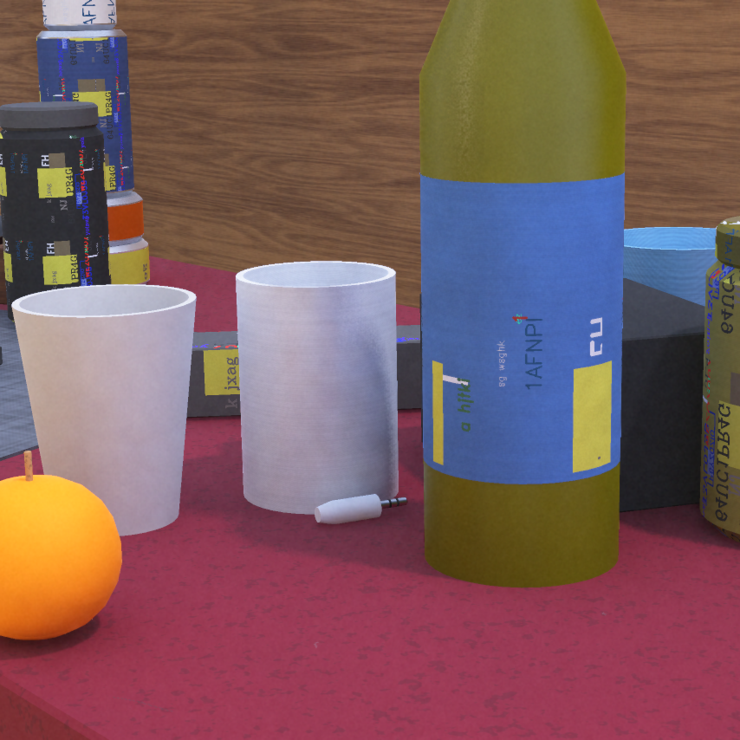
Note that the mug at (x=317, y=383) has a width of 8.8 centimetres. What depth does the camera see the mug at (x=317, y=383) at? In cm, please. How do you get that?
Real size ≈ 8.8 cm (as stated)
Opposite edges: (240, 390), (396, 384)
Size in pixels = √((396 - 240)² + (390 - 384)²) = 156 px
Focal length ≈ 1670 px
Distance = focal length · real size / size in pixels = 1670 · 8.8 / 156 = 94.2 cm
